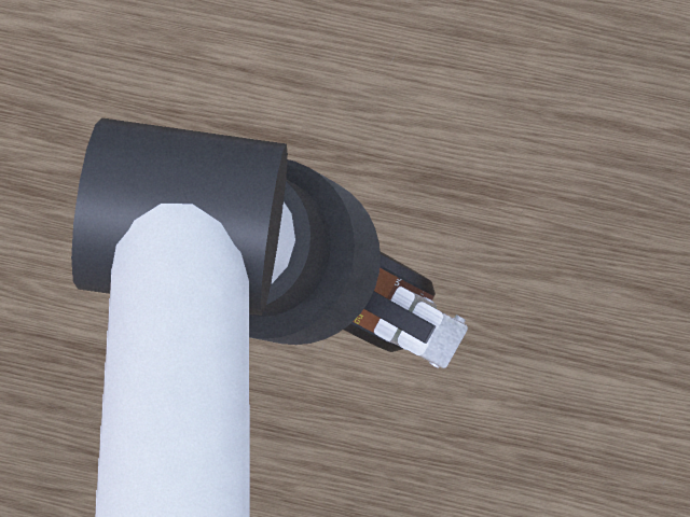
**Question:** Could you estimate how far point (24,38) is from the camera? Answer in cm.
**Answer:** 220

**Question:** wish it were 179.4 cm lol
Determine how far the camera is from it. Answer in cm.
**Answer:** 220

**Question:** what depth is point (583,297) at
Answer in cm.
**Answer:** 209.4

